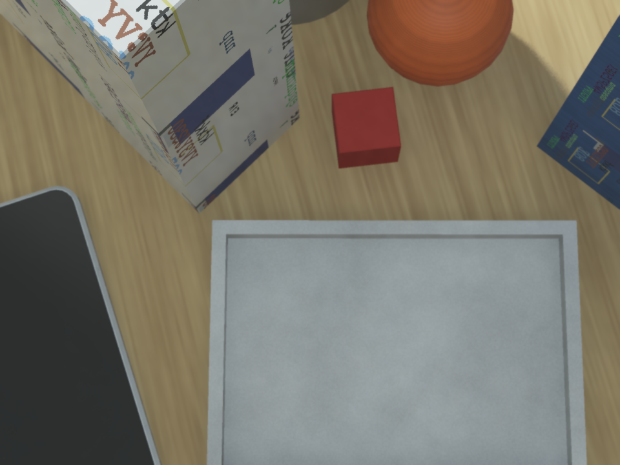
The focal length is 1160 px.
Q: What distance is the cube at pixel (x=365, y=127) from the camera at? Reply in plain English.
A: The camera sees the cube at pixel (x=365, y=127) at a depth of 47.6 cm.
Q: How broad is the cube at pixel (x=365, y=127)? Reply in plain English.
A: The width across the cube at pixel (x=365, y=127) works out to 2.6 cm.
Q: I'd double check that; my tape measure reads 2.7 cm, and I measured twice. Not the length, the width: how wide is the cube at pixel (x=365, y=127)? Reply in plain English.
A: The width across the cube at pixel (x=365, y=127) works out to 2.7 cm.
